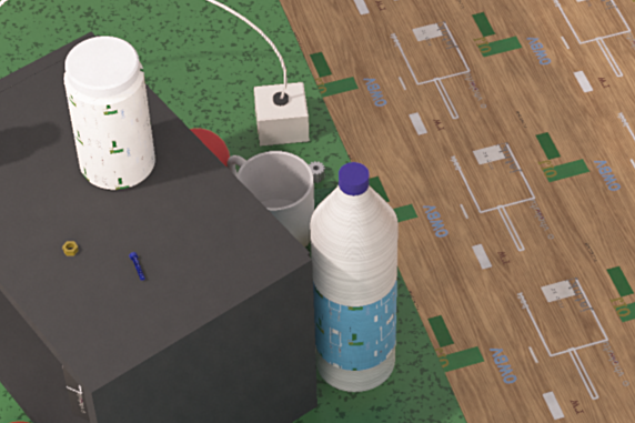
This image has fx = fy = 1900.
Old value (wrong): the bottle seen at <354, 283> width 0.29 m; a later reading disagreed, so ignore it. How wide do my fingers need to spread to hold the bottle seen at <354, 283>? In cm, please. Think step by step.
Distance from the camera ≈ 193.3 cm
Opposite edges: (313, 277), (396, 277)
Apparent size = 396 - 313 = 83 px
Real size = distance from the camera · apparent size / focal length = 193.3 · 83 / 1900 = 8.4 cm
